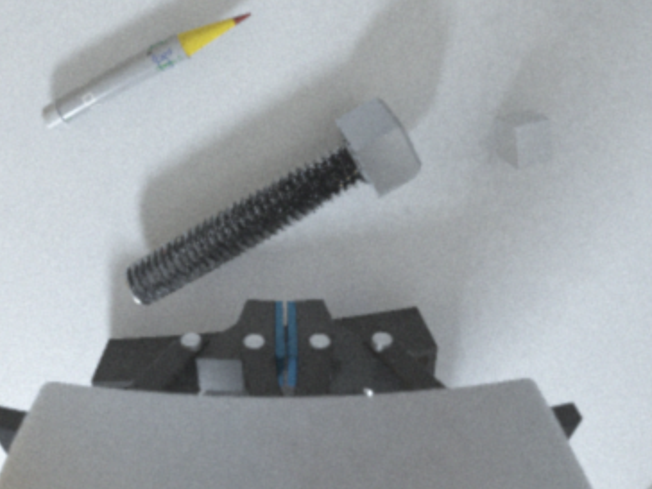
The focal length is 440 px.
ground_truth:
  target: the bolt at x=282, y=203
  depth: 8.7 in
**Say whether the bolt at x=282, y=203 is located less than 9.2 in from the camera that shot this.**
Yes

